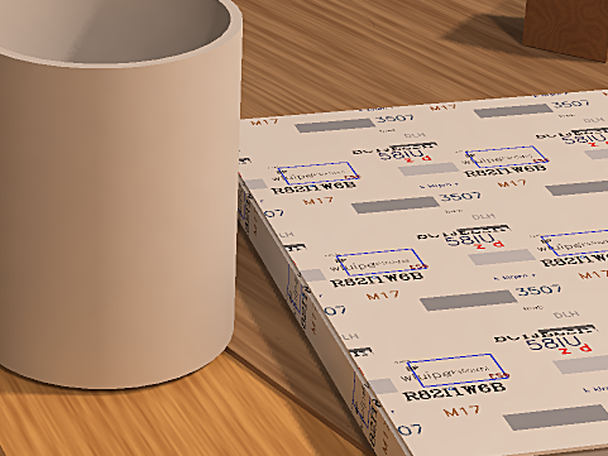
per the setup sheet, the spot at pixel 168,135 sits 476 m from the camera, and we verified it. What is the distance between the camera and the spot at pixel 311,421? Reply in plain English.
496 mm or so.
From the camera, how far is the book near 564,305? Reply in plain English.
Around 525 mm.
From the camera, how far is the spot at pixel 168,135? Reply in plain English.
Roughly 476 mm. The 476 m figure must have the wrong number or unit.
